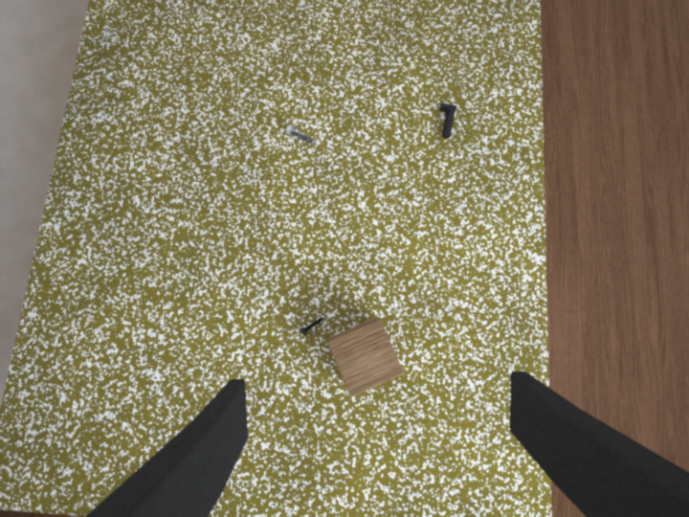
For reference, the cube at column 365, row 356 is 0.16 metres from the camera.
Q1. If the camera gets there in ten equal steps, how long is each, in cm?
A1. 1.6cm

